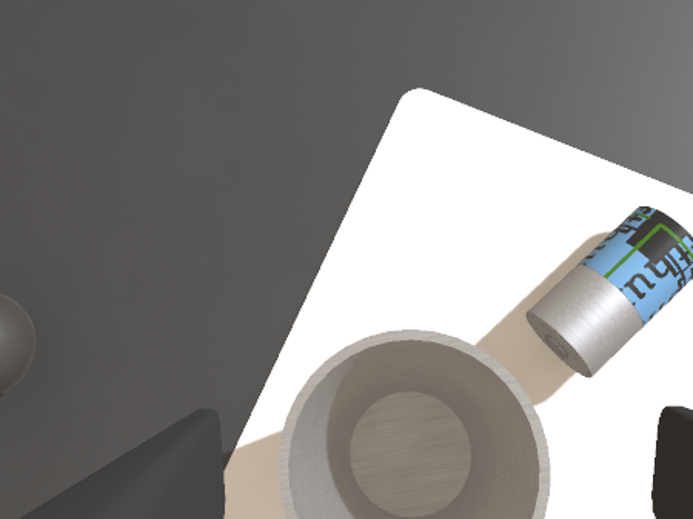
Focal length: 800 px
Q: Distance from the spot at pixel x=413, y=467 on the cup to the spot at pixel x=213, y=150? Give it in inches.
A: 6.1 in
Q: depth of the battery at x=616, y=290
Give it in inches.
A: 11.3 in
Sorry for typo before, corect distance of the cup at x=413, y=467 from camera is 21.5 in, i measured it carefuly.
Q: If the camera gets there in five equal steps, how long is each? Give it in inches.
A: 4.3 in
